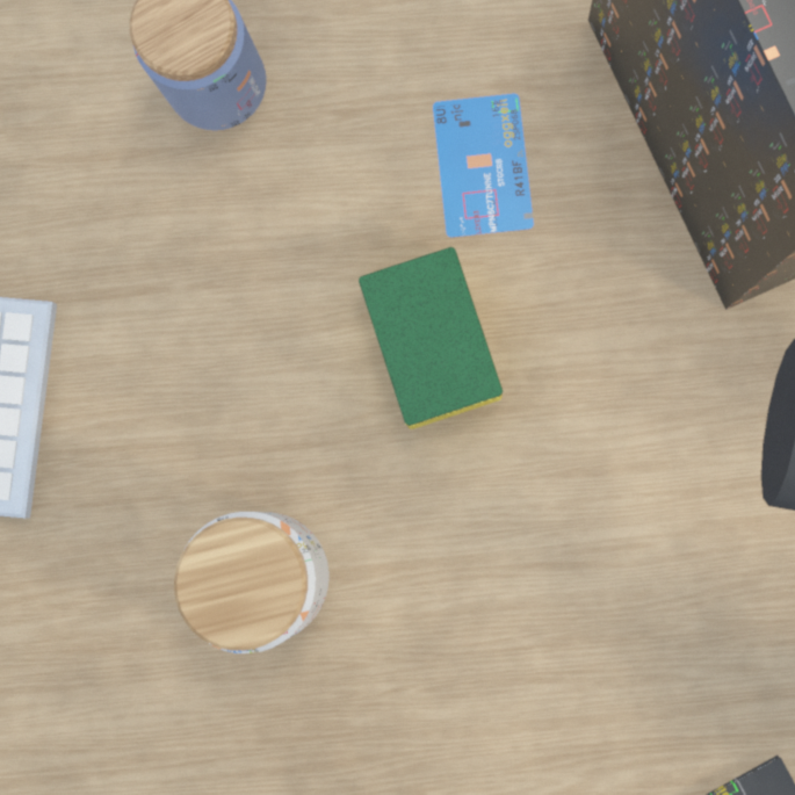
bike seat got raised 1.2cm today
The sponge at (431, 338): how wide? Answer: 6cm.
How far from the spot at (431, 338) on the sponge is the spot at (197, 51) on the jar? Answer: 20.8cm.
